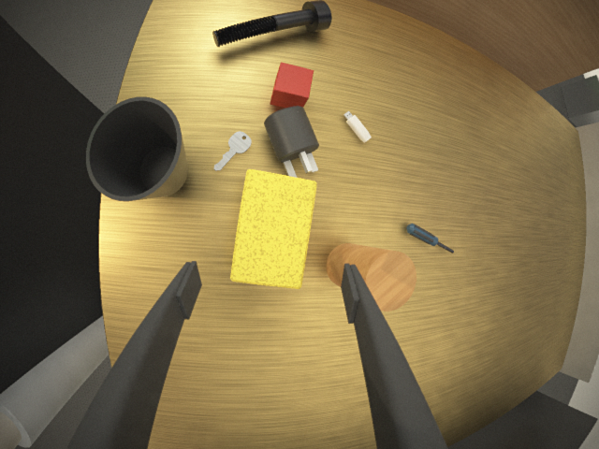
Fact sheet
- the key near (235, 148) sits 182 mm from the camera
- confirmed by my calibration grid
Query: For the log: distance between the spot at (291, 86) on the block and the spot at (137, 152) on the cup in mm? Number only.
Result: 115
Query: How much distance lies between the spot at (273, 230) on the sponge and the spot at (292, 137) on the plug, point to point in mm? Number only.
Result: 61
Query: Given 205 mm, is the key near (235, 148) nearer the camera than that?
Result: yes
